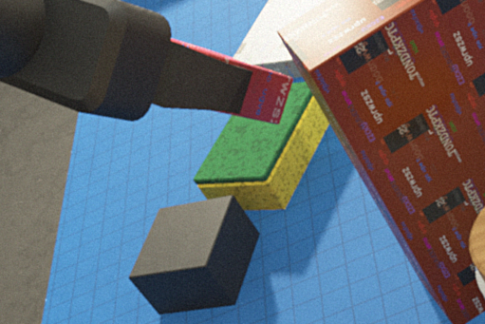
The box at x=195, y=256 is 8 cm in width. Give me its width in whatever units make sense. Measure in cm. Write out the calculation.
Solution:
Actual span = 8.0 cm (from the question)
So the width is 8.0 cm.
